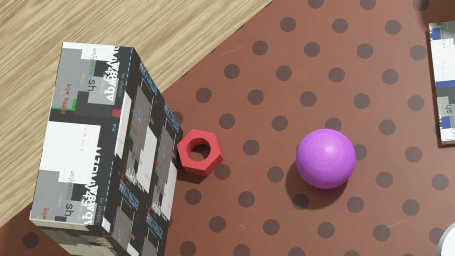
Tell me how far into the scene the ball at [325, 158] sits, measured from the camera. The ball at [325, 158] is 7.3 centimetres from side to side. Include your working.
True size = 7.3 cm (as stated)
Edges: (295, 158), (355, 158)
Apparent size = 355 - 295 = 60 px
Focal length ≈ 1270 px
Depth = focal length · true size / apparent size = 1270 · 7.3 / 60 = 154.5 cm
